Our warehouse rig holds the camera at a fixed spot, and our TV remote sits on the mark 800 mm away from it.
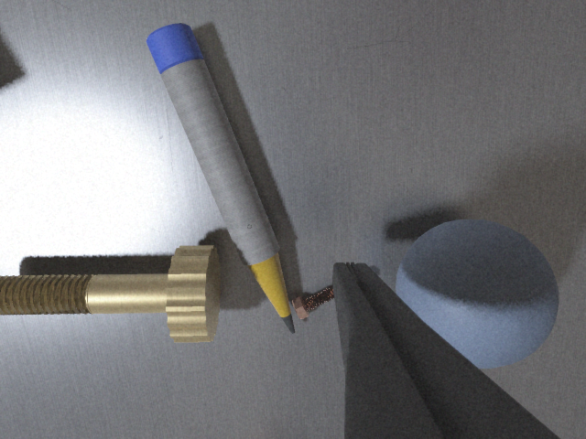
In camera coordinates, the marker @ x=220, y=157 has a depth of 143 mm.
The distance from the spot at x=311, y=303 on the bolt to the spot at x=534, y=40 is 144 mm.
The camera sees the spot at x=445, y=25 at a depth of 151 mm.
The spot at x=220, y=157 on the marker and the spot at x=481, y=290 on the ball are 102 mm apart.
